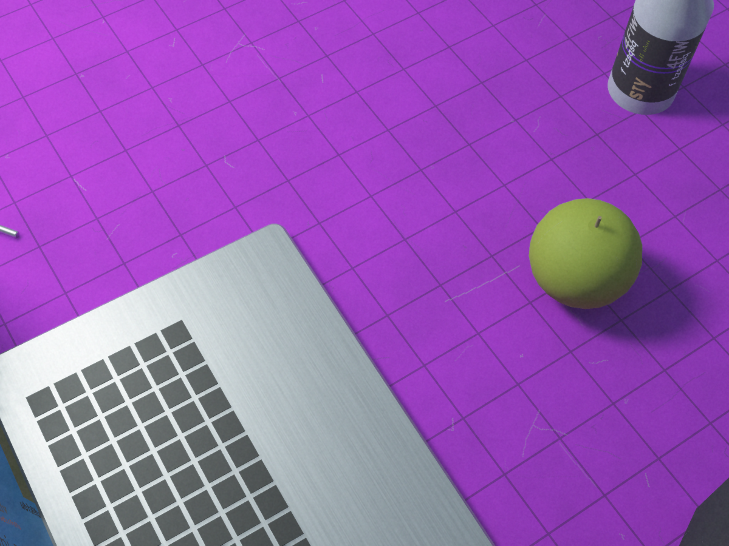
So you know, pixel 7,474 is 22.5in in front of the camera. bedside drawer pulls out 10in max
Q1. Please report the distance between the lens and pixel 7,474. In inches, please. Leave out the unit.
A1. 22.5

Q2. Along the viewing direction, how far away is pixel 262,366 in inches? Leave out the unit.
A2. 25.5

